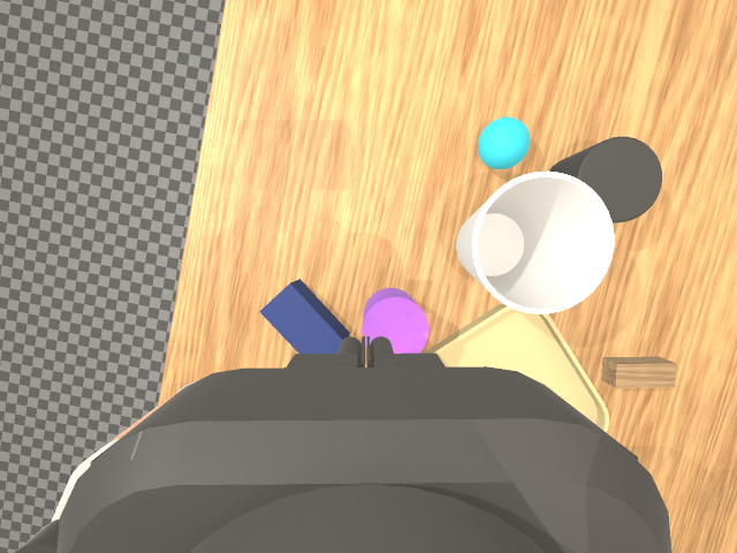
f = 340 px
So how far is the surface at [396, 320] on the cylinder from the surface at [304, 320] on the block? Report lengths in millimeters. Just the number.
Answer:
63
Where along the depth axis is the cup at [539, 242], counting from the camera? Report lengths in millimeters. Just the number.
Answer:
237
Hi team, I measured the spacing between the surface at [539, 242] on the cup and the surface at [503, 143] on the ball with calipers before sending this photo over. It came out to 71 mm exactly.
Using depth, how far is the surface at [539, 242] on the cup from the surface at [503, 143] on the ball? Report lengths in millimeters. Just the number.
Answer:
71
